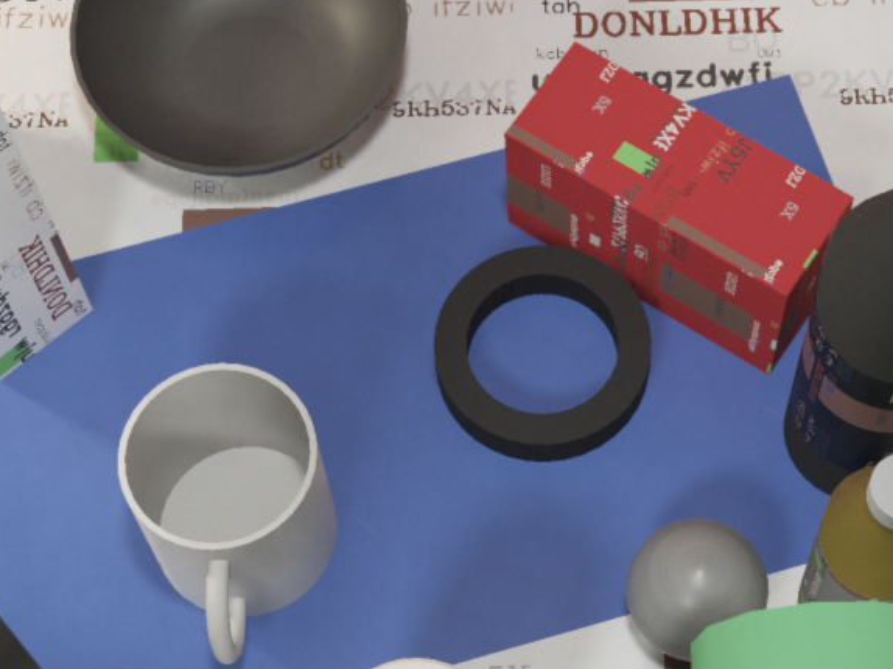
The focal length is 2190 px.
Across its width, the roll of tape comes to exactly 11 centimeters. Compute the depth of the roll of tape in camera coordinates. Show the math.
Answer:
True size ≈ 11.0 cm (your figure)
Edges: (434, 353), (649, 353)
Apparent size = 649 - 434 = 215 px
Depth = focal length · true size / apparent size = 2190 · 11.0 / 215 = 112.0 cm
